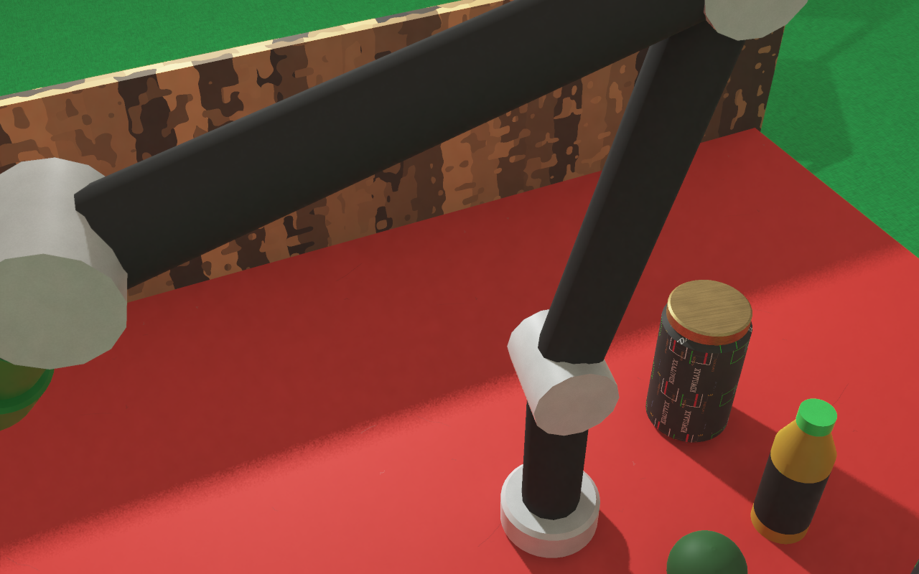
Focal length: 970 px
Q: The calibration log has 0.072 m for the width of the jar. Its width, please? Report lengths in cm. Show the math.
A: Real size ~ 7.2 cm (your figure)
No estimate is needed, so the answer is 7.2 cm.
